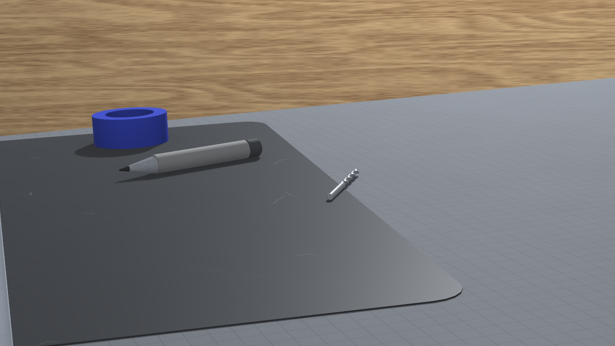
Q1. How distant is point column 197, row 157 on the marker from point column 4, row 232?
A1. approx. 154 millimeters

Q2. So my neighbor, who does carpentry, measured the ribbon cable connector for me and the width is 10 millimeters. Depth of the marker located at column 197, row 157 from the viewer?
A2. approx. 710 millimeters

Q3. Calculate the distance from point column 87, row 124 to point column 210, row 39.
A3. approx. 512 millimeters

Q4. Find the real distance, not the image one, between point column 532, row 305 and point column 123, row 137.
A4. approx. 393 millimeters

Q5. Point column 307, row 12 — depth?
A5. approx. 3883 millimeters

